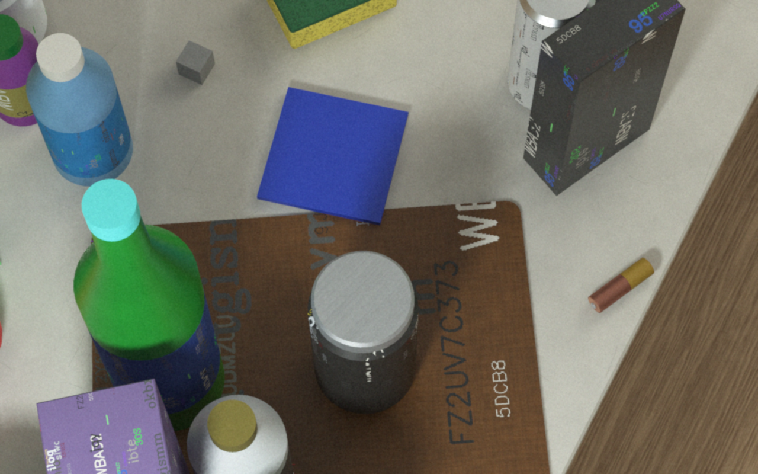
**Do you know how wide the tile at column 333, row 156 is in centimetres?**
9.2 centimetres

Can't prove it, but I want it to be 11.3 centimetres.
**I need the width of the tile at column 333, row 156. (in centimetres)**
9.2 centimetres

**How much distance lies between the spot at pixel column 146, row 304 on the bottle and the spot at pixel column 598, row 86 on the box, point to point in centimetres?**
33.8 centimetres

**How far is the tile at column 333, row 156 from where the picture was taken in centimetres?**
132 centimetres

